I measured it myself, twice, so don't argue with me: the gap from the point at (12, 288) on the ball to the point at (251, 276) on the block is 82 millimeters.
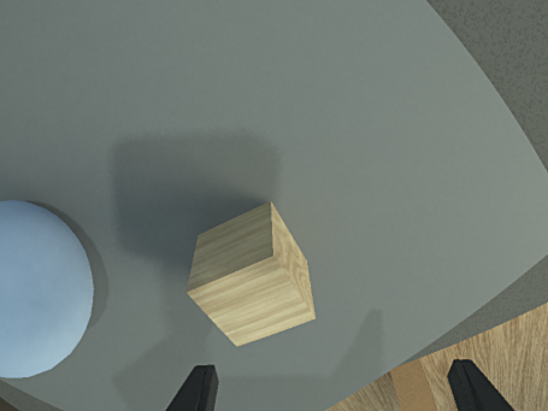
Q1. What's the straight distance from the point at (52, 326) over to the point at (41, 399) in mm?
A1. About 196 millimeters.

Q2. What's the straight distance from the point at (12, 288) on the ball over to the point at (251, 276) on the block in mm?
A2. 82 millimeters.

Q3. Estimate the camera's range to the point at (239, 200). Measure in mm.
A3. About 157 millimeters.

